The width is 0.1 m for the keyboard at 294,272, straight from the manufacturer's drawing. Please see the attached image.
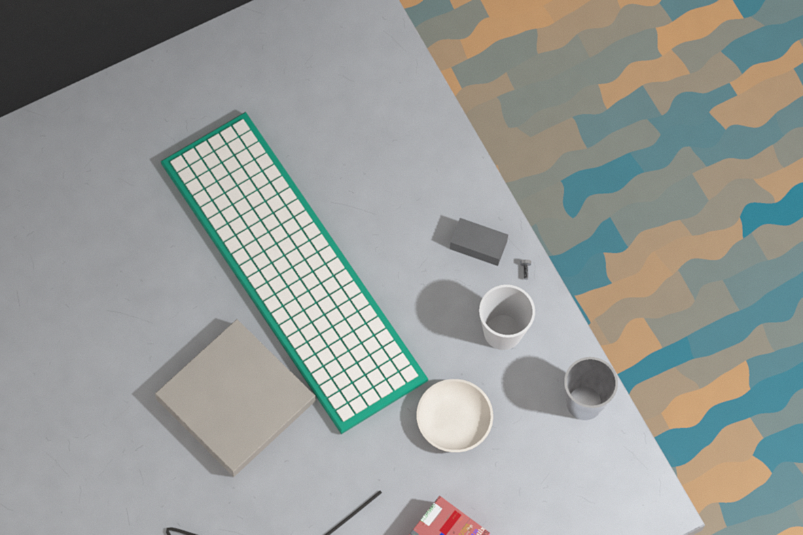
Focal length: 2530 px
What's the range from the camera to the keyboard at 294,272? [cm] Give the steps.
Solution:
True size ≈ 10.0 cm (your figure)
Edge pixels: (251, 299), (335, 243)
Size in the image = √((335 − 251)² + (299 − 243)²) = 101 px
Distance = focal length × true size / size in the image = 2530 × 10.0 / 101 = 250.5 cm
